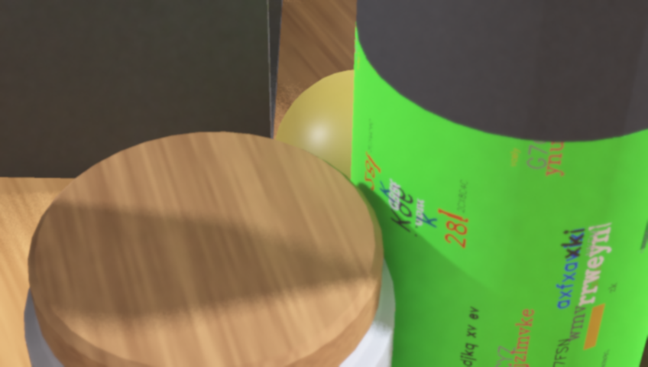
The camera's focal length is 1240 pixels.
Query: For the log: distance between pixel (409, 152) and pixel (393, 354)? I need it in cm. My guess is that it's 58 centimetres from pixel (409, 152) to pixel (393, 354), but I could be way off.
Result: around 7.2 cm
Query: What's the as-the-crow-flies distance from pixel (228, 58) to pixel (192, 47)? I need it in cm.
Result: around 1.3 cm
